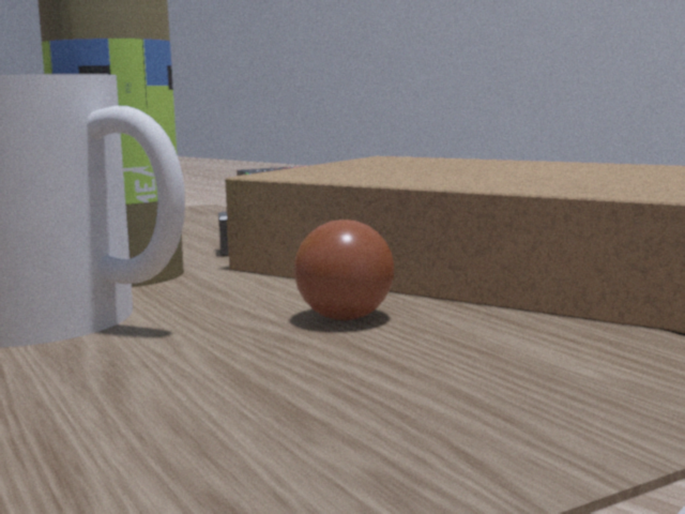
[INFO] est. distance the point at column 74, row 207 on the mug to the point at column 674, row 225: 22 cm.
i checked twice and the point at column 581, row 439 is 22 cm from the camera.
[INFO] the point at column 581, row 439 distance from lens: 22 cm.
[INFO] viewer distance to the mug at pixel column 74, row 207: 31.5 cm.
